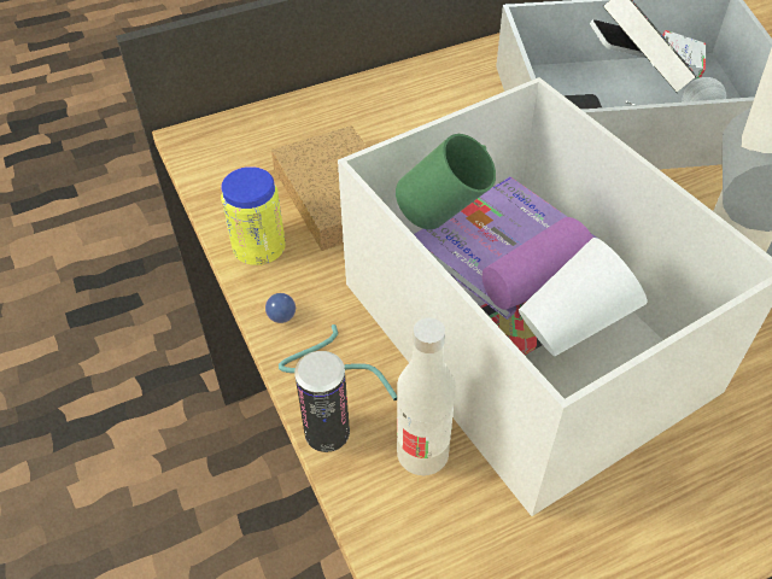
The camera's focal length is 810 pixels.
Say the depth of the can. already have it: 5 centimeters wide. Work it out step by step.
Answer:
Actual span ≈ 5.0 cm (from the question)
Edges: (300, 404), (346, 399)
Span in the image = √((346 − 300)² + (404 − 399)²) = 46 px
Depth = focal length × actual span / span in the image = 810 × 5.0 / 46 = 88.0 cm
